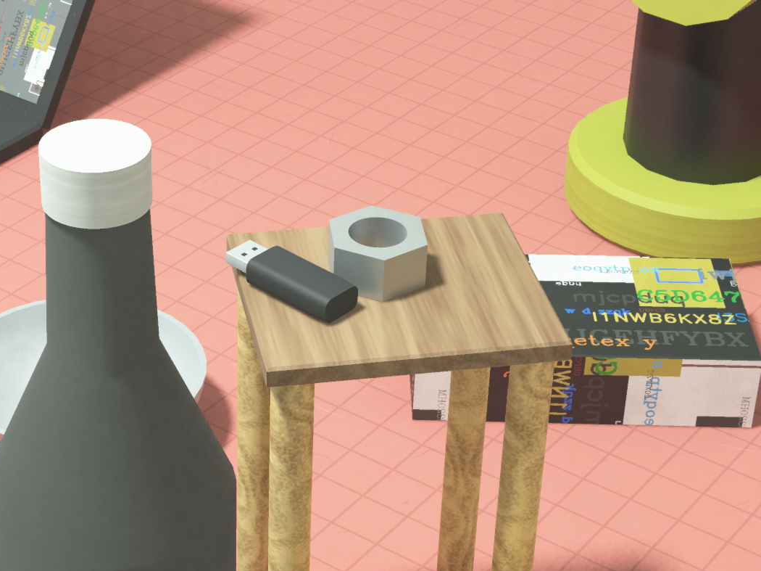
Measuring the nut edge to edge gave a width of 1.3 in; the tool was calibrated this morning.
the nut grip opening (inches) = 1.3
